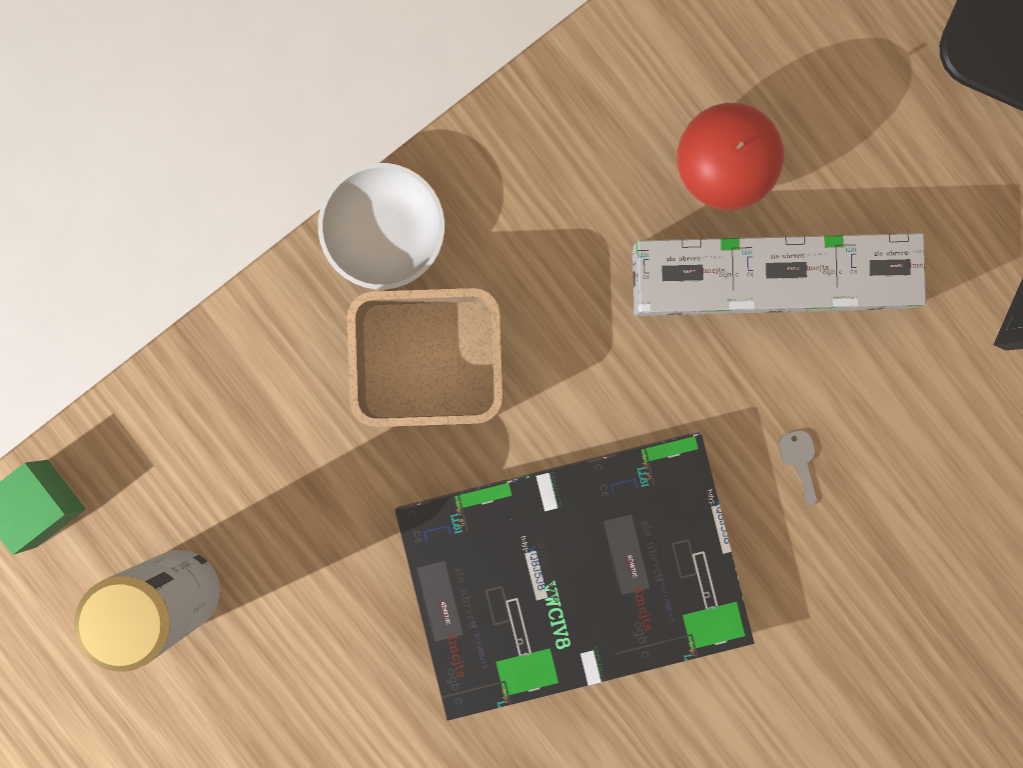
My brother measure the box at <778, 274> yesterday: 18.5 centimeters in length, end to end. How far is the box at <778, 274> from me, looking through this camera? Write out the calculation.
Physical size = 18.5 cm, as given
Opposite edges: (634, 278), (924, 270)
Apparent size = sqrt((924 - 634)^2 + (278 - 270)^2) = 290 px
Focal length: about 1300 px
Depth = focal length * physical size / apparent size = 1300 * 18.5 / 290 = 82.9 cm
